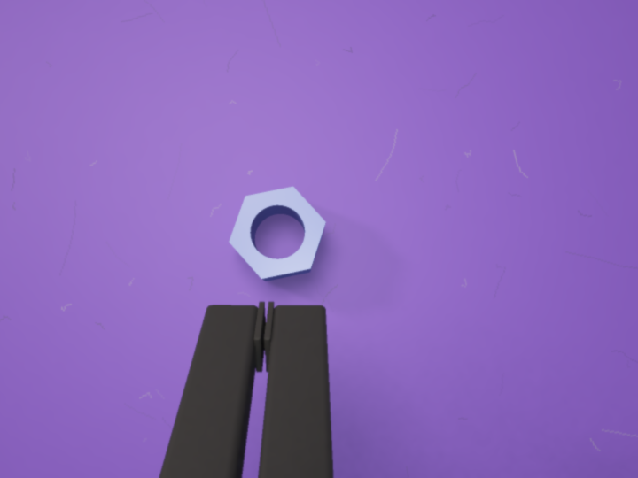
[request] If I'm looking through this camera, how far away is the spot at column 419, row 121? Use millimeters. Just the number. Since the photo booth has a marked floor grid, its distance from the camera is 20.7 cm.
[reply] 207
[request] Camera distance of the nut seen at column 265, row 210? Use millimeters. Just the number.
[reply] 186
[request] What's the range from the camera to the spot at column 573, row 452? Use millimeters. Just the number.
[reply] 188
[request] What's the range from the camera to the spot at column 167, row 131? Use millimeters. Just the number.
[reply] 204
